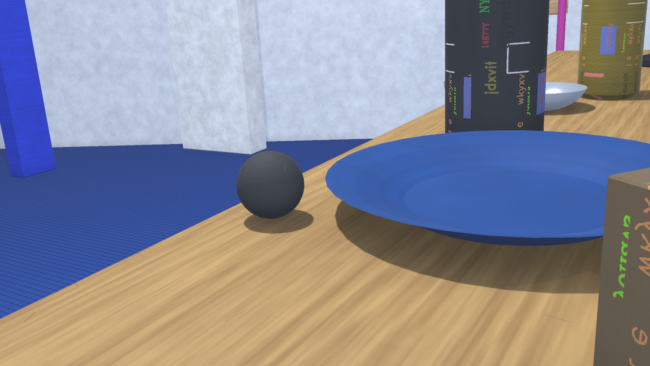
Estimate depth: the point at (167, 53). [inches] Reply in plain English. About 139.9 inches.
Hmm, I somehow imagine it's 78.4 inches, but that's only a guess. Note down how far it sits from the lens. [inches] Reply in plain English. 139.9 inches from the camera.
